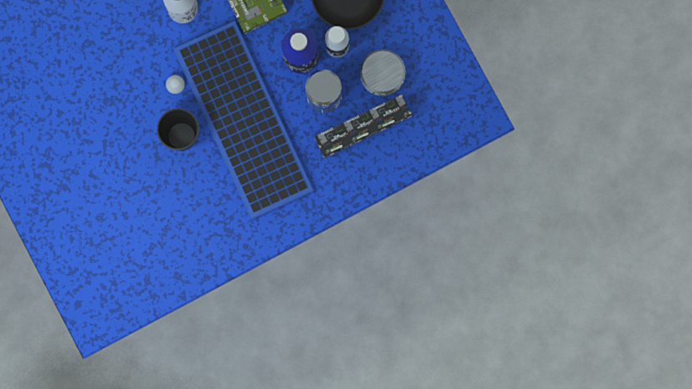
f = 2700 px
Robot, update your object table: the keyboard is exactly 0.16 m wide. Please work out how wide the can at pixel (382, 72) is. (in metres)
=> 0.1 m
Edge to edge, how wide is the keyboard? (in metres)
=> 0.16 m
